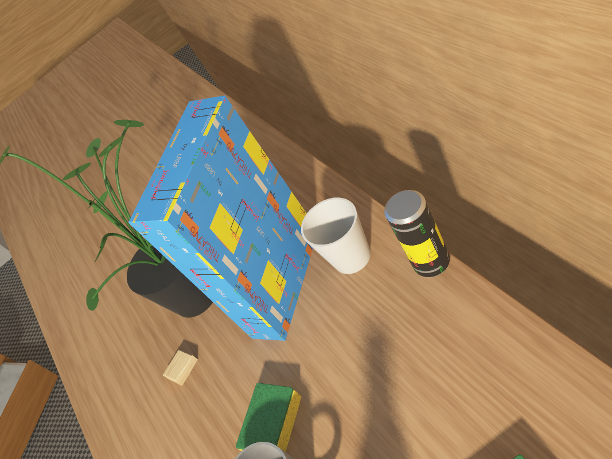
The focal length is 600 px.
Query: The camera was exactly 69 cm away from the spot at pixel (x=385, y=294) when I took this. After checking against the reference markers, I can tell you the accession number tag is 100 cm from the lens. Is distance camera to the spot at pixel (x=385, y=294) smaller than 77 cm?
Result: yep
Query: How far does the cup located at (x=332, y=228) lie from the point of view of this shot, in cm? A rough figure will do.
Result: 74
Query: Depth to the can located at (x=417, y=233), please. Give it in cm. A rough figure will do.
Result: 61
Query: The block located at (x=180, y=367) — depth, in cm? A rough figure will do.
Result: 73
